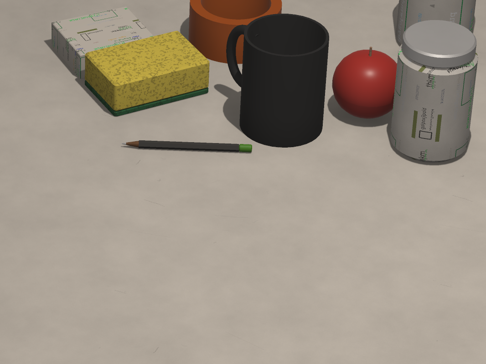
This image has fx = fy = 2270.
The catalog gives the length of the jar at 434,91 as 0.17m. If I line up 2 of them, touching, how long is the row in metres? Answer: 0.34m
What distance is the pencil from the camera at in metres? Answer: 2.75m
